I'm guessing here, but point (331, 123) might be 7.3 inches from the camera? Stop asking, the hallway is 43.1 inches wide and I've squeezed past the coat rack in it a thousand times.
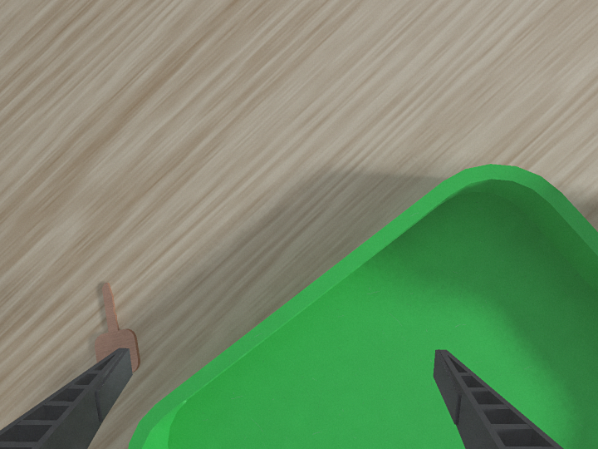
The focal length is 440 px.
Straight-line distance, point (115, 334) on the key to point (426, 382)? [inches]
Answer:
7.5 inches.
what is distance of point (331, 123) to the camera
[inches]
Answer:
11 inches.
